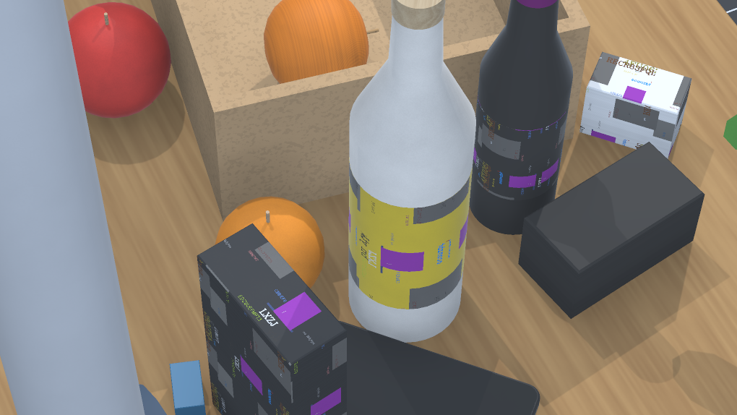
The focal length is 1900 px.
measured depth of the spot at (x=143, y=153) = 136.1 centimeters
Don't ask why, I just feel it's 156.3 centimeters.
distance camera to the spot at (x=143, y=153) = 136.1 centimeters
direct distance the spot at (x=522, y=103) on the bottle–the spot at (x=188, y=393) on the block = 28.2 centimeters
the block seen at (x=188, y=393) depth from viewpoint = 121.5 centimeters
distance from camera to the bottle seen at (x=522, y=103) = 120.9 centimeters
